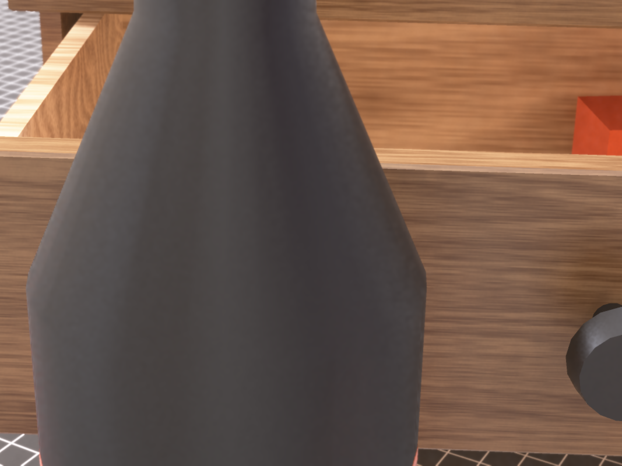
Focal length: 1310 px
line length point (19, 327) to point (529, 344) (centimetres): 13.1
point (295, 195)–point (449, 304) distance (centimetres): 11.9
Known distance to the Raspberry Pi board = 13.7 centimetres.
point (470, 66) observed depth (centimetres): 52.6
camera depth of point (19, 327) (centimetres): 33.8
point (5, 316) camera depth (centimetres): 33.7
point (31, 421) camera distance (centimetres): 35
